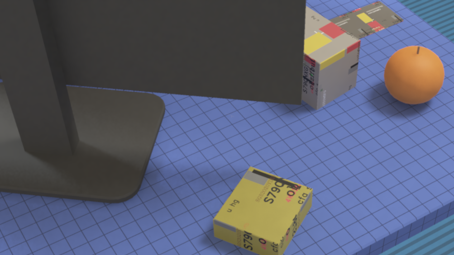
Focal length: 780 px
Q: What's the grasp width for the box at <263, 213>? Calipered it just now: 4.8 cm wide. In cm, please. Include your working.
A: Real size: about 4.8 cm (your figure)
Answer: 4.8 cm
